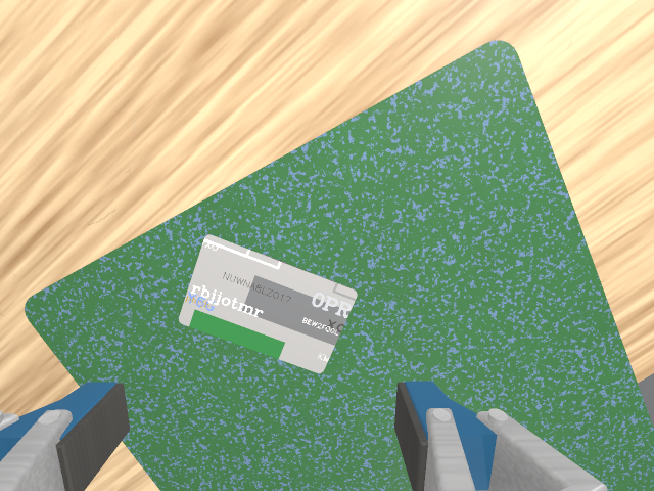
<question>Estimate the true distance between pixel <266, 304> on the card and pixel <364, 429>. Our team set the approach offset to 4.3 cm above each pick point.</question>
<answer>Roughly 9.7 cm</answer>
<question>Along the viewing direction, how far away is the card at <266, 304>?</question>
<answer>Roughly 17.2 cm</answer>
